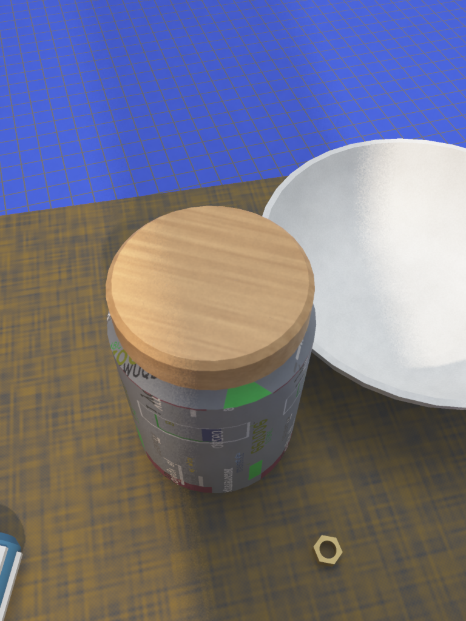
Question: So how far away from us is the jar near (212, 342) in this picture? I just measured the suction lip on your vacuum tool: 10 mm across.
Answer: 153 mm.

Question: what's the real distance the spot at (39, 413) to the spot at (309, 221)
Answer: They're about 161 mm apart.

